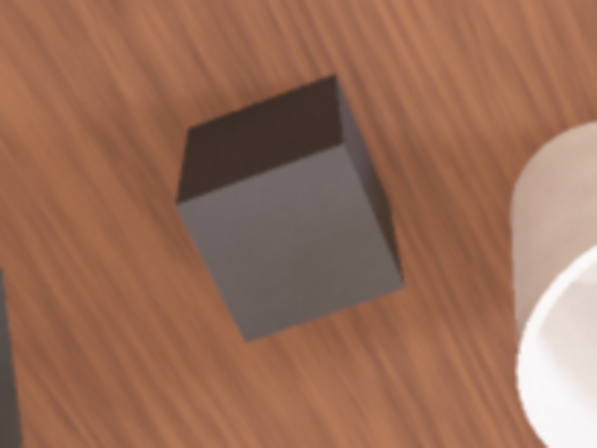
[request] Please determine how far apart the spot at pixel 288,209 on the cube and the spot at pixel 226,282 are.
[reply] 2.9 cm
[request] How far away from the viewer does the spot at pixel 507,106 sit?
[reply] 35.7 cm
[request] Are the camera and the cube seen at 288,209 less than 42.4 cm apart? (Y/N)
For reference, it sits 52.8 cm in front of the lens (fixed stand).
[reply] N
